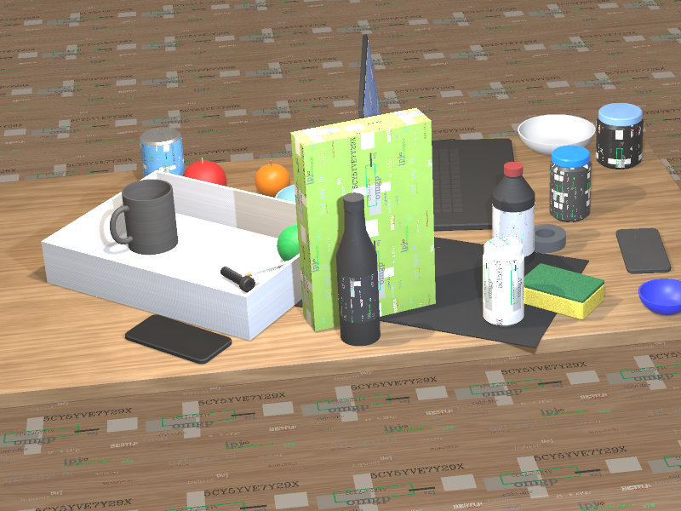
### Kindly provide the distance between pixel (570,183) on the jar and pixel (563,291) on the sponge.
Roughly 0.3 metres.

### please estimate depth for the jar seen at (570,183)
Roughly 2.7 metres.

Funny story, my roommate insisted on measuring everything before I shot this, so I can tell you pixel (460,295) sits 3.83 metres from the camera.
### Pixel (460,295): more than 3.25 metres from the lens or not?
Yes.

